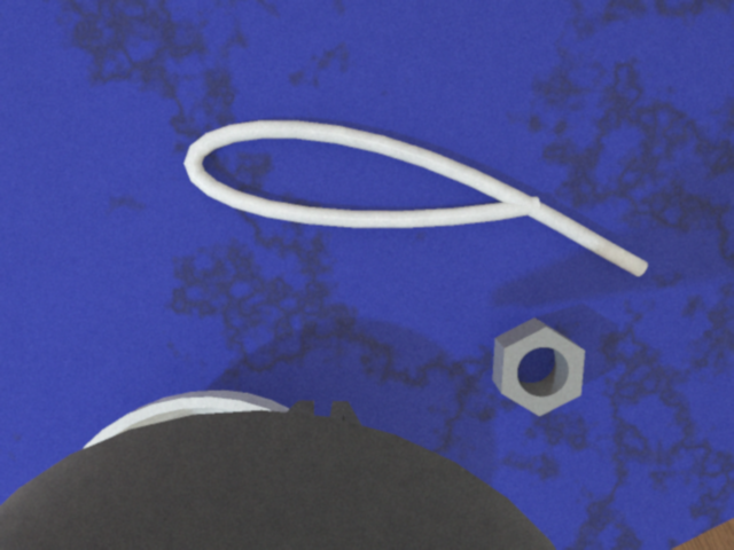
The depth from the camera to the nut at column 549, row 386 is 19.8 cm.
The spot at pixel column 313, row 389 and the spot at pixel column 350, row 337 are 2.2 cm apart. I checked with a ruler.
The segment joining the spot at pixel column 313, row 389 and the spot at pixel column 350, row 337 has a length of 2.2 cm.
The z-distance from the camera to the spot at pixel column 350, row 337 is 20.1 cm.
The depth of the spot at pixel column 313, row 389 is 20.4 cm.
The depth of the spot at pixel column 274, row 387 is 20.4 cm.
